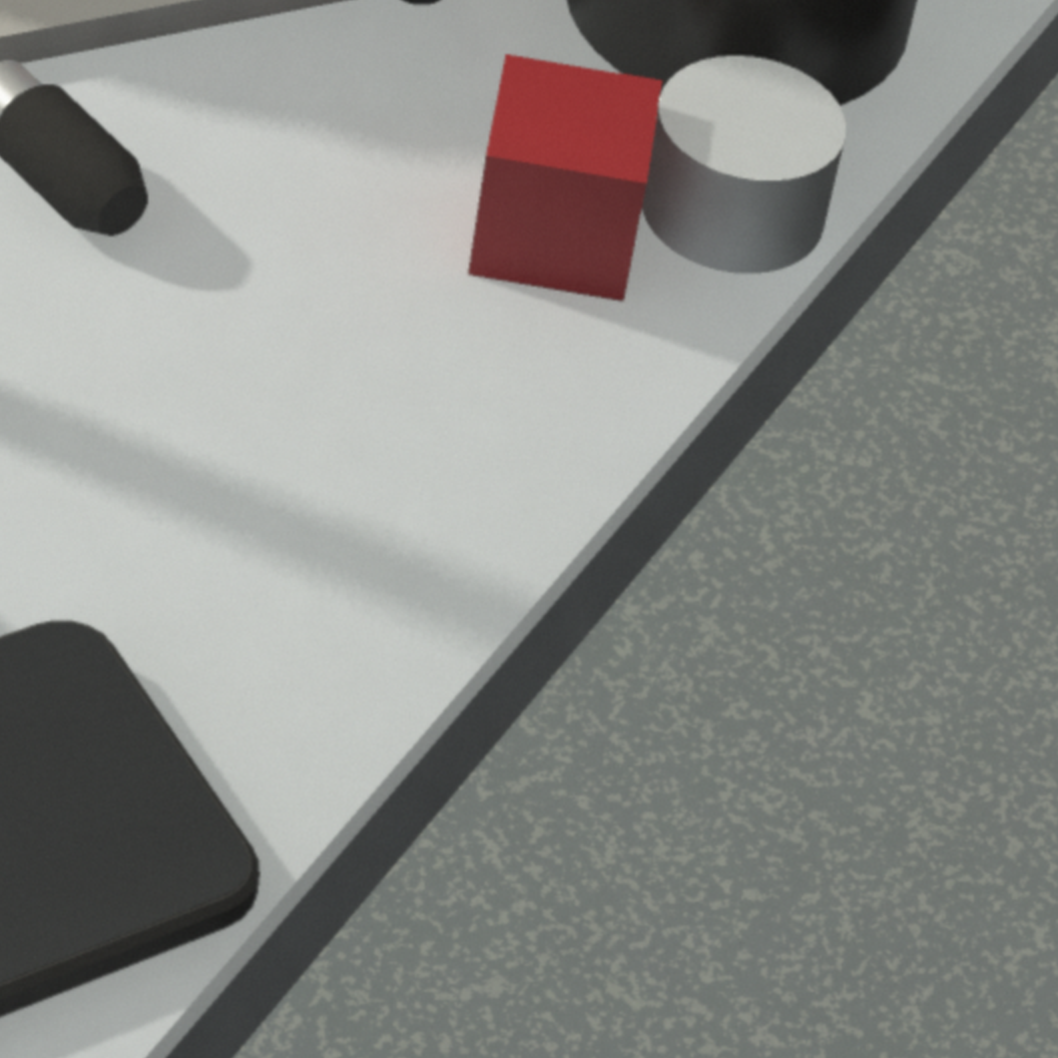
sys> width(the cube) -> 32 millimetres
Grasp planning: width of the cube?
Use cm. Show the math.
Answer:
Actual span ≈ 3.2 cm (from the question)
There's nothing to calculate: the width is 3.2 cm.
